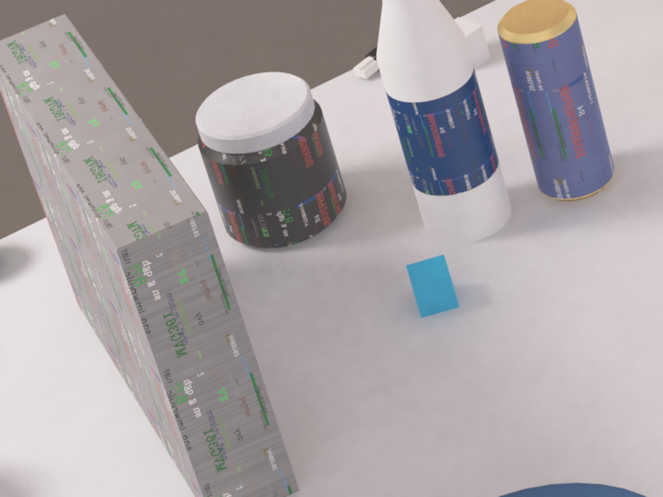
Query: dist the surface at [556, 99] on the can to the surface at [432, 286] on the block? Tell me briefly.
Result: About 0.15m apart.
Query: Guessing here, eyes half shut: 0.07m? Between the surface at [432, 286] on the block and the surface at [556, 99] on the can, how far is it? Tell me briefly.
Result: About 0.15m, straight-line.
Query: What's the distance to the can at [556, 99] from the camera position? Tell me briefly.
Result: Roughly 2.14m.
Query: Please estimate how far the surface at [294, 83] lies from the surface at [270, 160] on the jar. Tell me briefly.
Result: Around 0.06m.
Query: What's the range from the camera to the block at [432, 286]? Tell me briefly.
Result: 2.11m.
